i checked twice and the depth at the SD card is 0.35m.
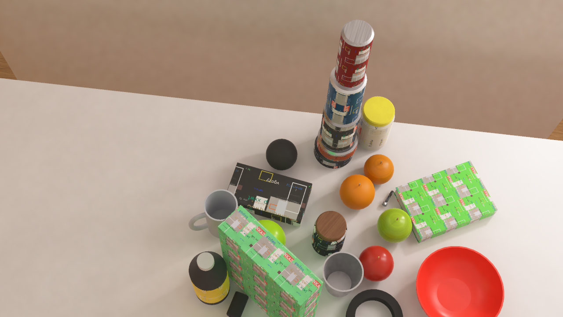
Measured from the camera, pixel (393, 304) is 1.37m away.
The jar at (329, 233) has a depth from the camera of 1.35m.
